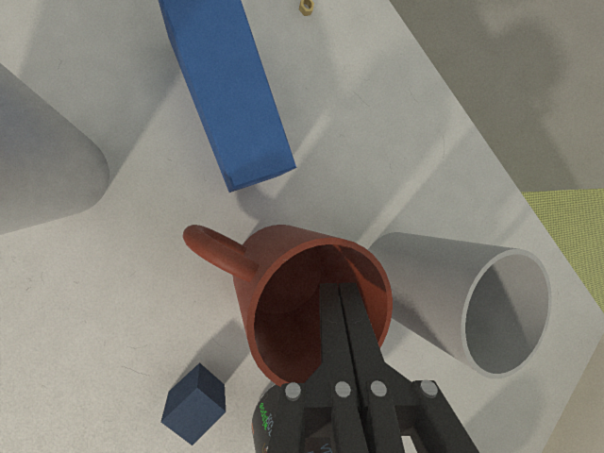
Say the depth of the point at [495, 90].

about 18.8in

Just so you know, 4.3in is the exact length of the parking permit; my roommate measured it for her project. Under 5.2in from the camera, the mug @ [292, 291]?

no

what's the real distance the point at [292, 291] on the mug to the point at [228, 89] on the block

about 5.6in

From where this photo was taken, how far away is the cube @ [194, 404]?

about 6.2in

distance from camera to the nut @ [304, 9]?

about 7.2in

